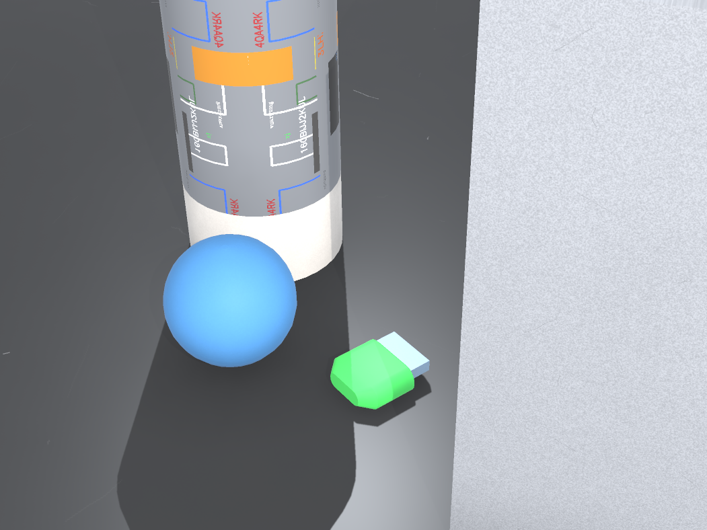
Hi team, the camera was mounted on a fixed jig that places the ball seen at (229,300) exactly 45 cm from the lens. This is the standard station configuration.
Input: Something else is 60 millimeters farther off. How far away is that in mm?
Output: 510 millimeters.
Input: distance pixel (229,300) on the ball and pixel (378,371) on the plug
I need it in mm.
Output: Approx. 68 millimeters.
